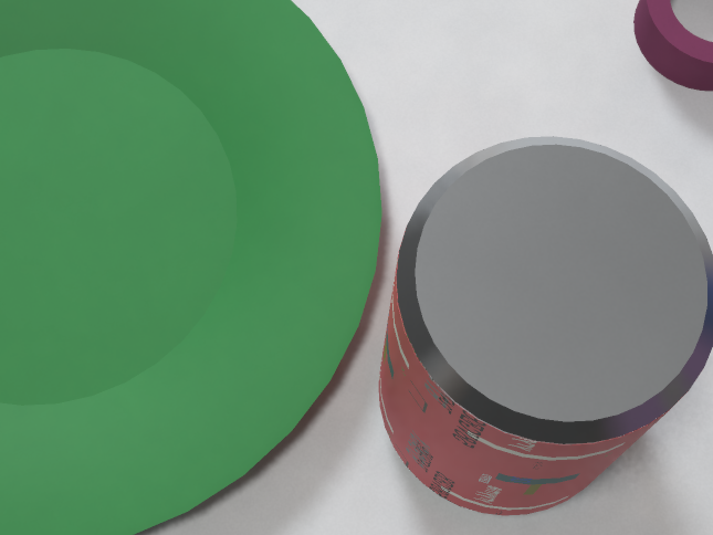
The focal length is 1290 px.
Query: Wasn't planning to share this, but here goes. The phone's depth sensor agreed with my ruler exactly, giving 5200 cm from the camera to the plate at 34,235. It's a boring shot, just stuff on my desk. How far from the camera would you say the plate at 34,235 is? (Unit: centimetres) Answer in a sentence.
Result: About 40.5 cm, going by the photo. Is 5200 cm a typo?
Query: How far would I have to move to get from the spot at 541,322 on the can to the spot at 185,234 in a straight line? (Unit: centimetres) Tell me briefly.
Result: Close to 15.3 cm.
